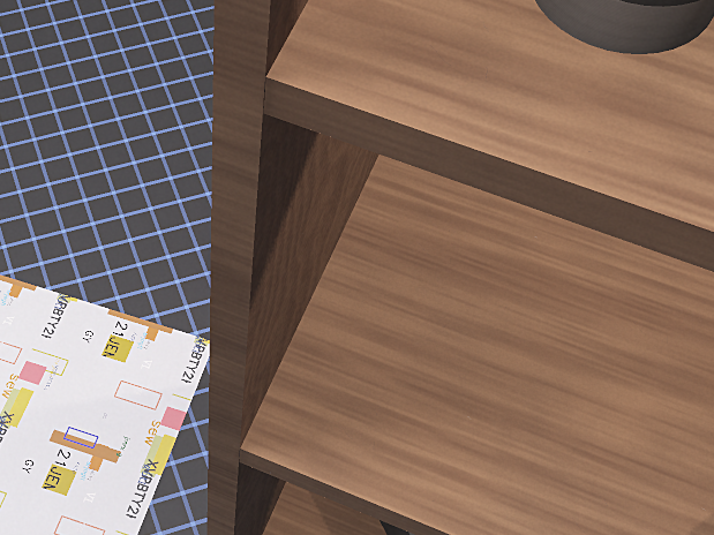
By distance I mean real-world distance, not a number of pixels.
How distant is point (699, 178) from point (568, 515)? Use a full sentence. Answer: The direct distance between point (568, 515) and point (699, 178) works out to 204 millimetres.
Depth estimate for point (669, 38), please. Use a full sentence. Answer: The distance from the camera to point (669, 38) is 283 millimetres.
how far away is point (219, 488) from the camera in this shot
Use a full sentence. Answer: Point (219, 488) is at a depth of 479 millimetres.
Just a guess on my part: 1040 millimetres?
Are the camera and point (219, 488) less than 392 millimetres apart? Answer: no
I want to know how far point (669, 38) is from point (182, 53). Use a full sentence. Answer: The direct distance between point (669, 38) and point (182, 53) works out to 576 millimetres.
